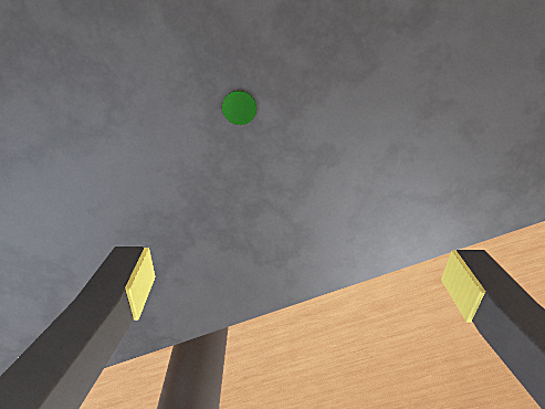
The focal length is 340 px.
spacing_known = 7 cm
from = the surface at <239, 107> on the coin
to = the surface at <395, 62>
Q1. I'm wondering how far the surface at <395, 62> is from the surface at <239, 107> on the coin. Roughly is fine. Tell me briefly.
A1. Straight line: 7 cm.

